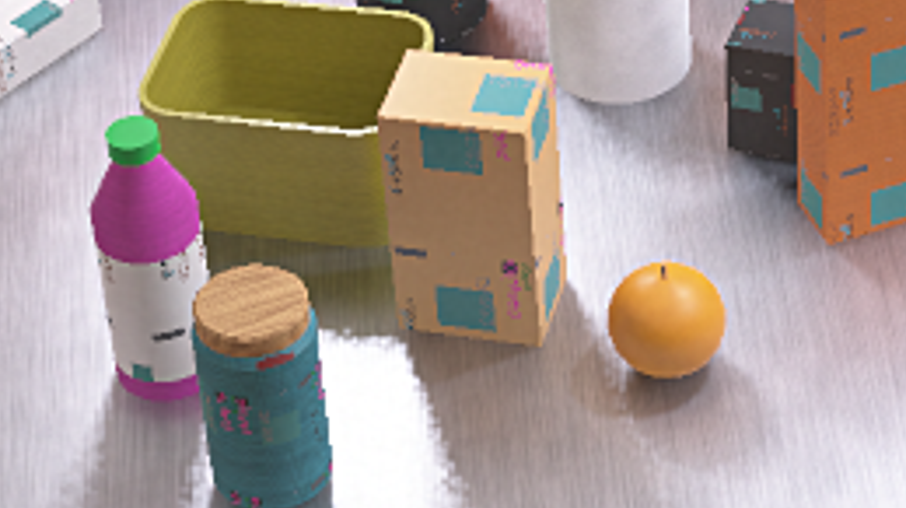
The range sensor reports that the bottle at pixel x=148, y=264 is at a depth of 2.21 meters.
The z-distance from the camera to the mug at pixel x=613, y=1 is 2.4 meters.
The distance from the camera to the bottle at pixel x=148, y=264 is 2.21 meters.
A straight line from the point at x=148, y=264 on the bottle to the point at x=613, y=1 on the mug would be 0.39 meters long.
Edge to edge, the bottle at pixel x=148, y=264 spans 0.06 meters.
